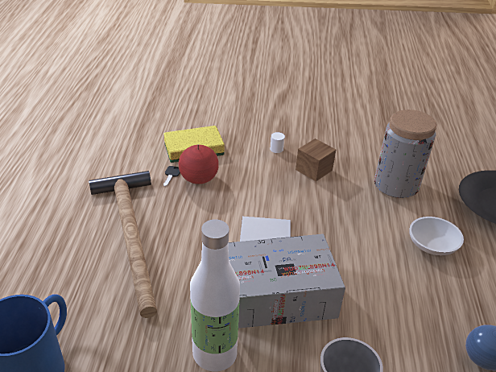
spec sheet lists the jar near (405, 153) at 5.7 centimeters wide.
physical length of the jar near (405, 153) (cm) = 11.4
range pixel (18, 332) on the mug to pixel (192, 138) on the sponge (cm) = 39.2
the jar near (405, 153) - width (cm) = 5.7
